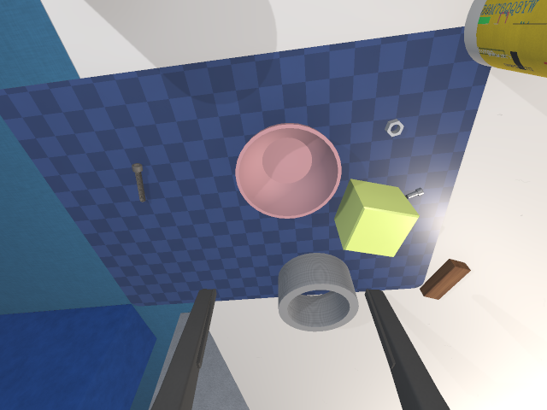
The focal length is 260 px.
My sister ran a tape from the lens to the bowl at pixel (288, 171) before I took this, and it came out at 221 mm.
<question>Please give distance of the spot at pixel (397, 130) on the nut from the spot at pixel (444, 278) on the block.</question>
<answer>Around 185 mm.</answer>
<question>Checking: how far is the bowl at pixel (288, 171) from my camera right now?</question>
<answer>221 mm.</answer>
